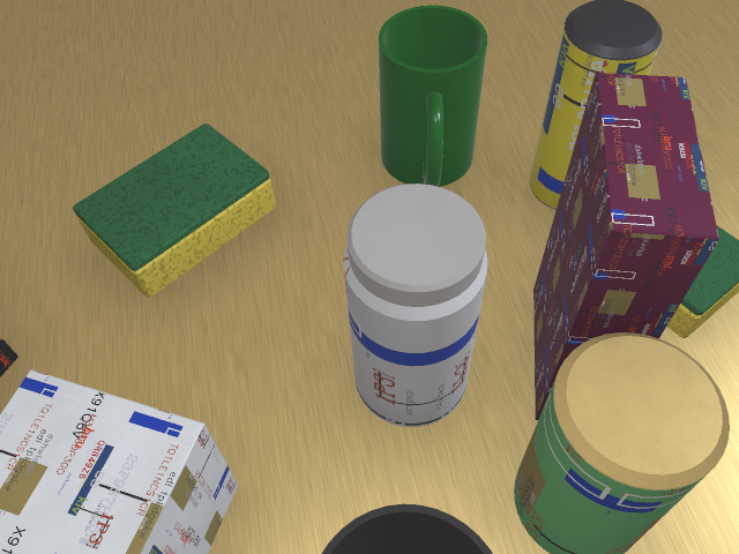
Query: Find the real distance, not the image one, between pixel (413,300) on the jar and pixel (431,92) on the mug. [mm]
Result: 186mm.
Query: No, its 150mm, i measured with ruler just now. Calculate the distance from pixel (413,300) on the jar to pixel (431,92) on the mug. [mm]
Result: 150mm.
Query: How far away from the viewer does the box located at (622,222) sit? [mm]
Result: 208mm.
